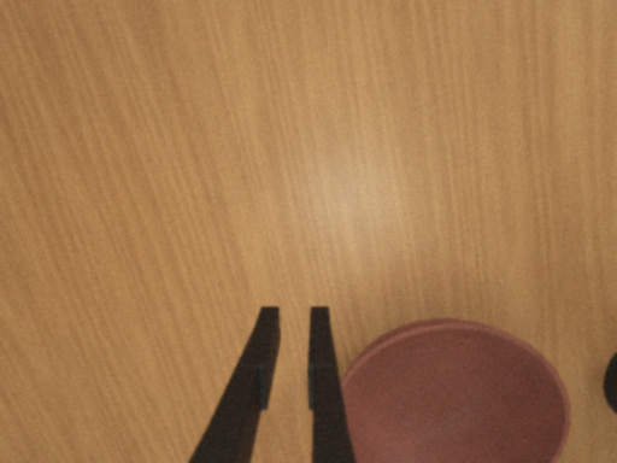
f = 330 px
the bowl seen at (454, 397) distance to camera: 23.7 centimeters.
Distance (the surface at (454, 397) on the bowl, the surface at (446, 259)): 10.4 centimeters.
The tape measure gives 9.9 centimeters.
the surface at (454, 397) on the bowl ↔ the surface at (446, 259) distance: 9.9 centimeters.
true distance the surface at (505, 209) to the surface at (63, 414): 34.7 centimeters.
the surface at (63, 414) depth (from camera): 25.3 centimeters.
